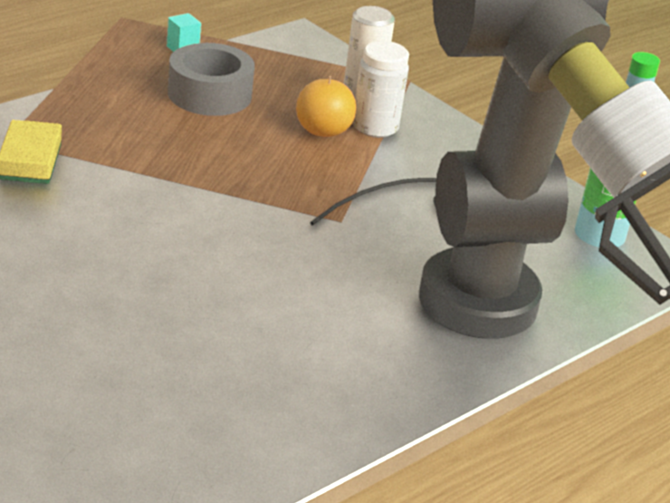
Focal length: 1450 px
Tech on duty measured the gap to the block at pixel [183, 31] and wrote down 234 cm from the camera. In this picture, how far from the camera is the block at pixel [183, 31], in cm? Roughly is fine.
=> 234 cm
